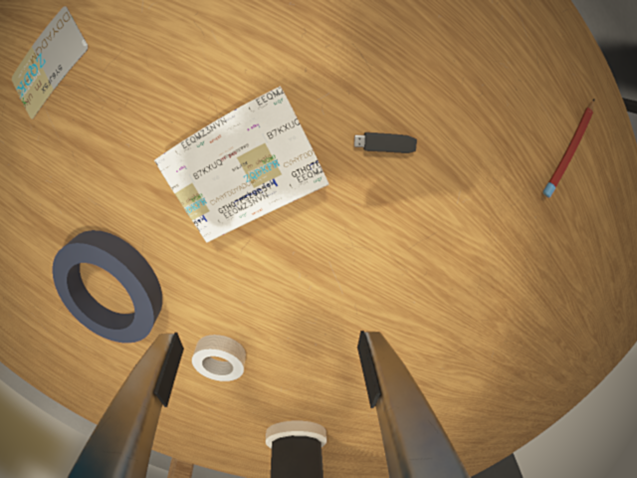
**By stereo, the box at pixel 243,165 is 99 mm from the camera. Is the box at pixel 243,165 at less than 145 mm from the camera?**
Yes.

